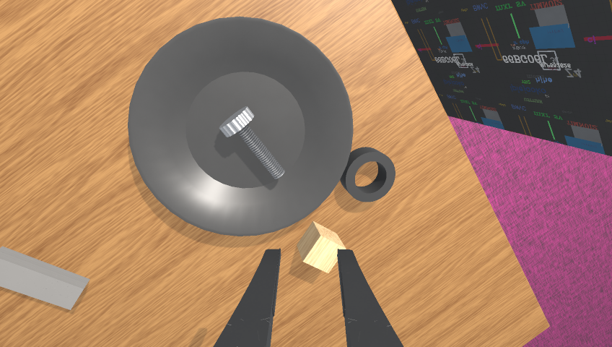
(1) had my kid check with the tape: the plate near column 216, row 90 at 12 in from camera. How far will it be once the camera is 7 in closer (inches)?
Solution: It works out to 5 in.
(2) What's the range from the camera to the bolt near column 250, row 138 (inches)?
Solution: The depth is 11.9 in.
